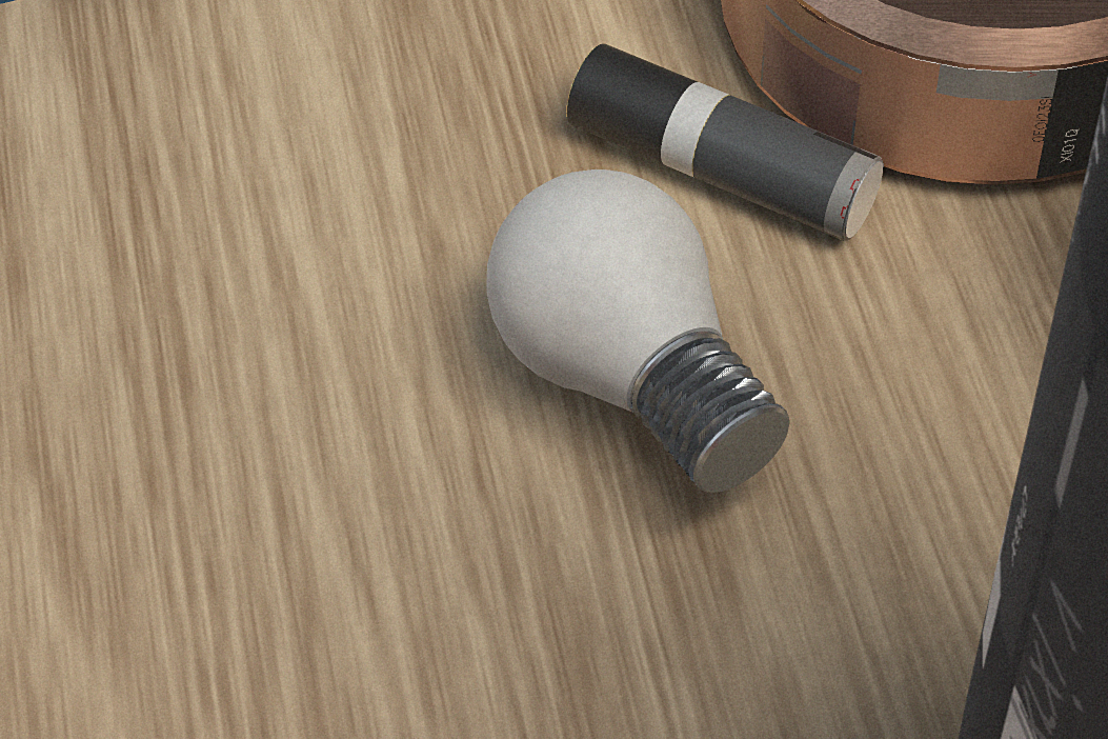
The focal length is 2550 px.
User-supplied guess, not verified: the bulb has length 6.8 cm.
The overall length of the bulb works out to 5.1 cm.
